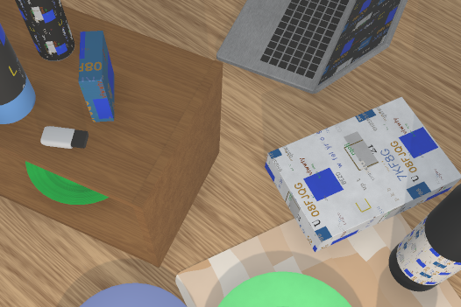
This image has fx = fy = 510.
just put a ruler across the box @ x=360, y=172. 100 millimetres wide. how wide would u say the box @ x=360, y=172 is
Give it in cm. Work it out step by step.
Real size: about 10.0 cm (your figure)
So the width is 10.0 cm.
